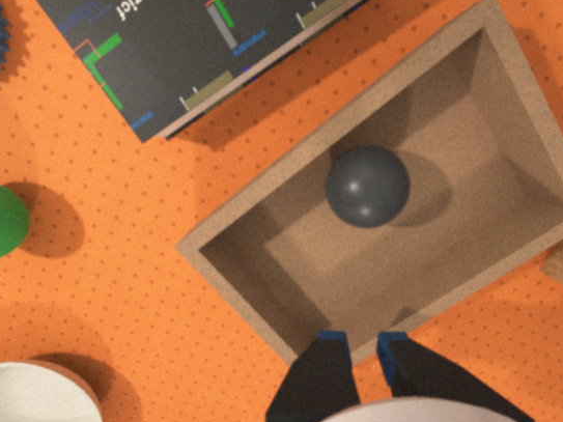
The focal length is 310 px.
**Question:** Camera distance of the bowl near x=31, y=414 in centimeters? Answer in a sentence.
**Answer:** The depth of the bowl near x=31, y=414 is 21.5 cm.

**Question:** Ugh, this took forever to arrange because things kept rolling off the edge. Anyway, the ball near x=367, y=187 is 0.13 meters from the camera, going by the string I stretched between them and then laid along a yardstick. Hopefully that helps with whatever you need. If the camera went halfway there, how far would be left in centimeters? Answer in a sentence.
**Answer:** That would be 6.5 cm.

